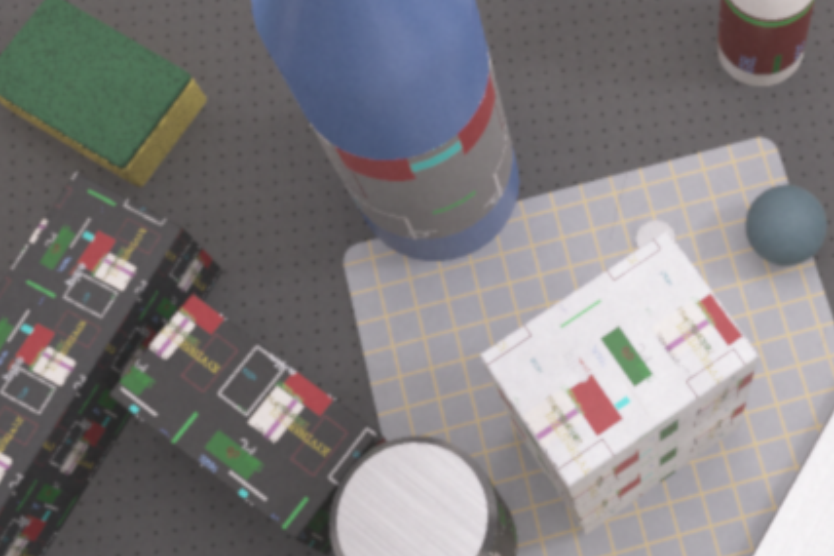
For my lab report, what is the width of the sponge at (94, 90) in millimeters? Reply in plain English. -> 66 millimeters
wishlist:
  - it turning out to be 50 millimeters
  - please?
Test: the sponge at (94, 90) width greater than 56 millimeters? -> yes
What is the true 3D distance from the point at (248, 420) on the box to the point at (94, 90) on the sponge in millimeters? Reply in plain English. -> The distance is about 220 millimeters.
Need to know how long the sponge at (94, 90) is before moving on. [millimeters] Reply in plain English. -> around 102 millimeters
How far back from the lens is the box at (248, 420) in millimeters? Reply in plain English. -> 725 millimeters or so.
